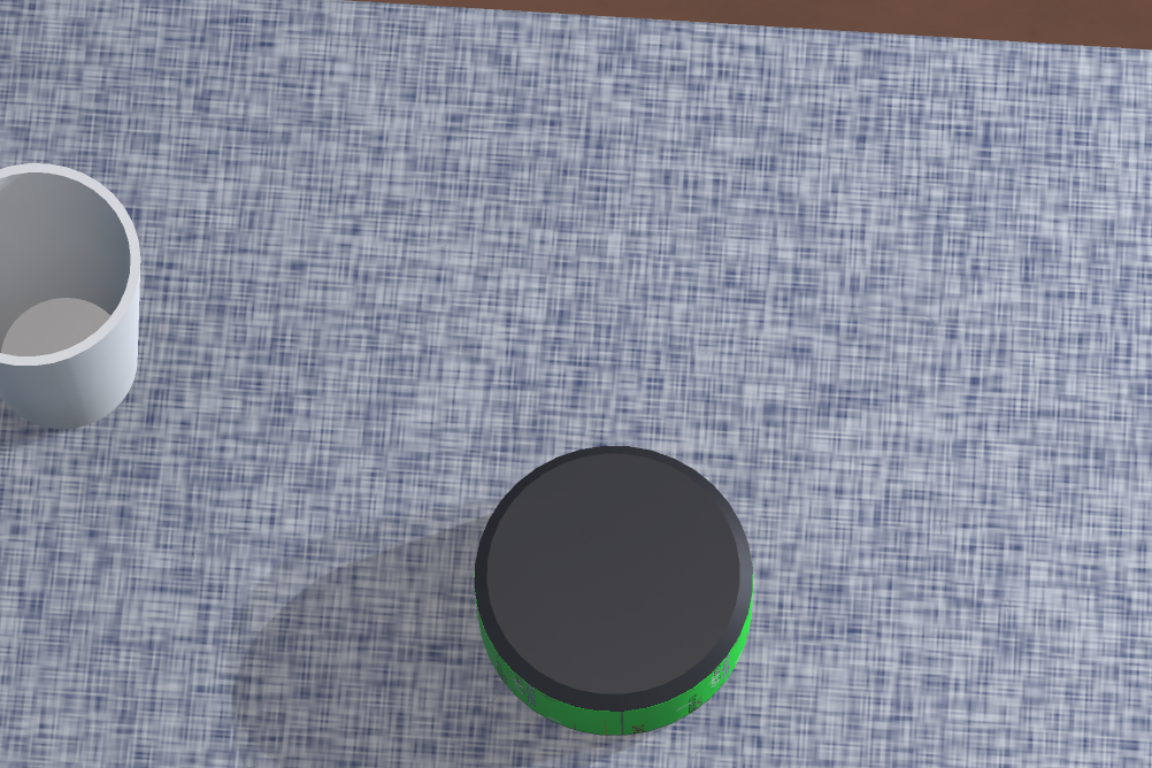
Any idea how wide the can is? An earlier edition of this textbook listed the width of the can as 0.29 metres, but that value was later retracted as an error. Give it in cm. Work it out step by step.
Depth: about 144.6 cm
Endpoints: (475, 590), (752, 590)
Size in the image = 752 - 475 = 277 px
Focal length: about 4760 px
Real size = depth * size in the image / focal length = 144.6 * 277 / 4760 = 8.4 cm
